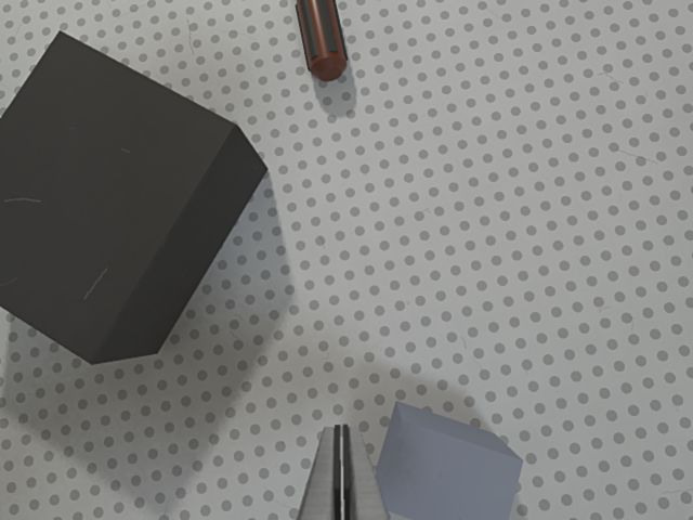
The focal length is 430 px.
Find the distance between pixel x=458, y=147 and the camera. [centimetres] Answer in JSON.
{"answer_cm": 18}
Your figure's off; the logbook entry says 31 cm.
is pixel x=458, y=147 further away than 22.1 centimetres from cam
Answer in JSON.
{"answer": true}
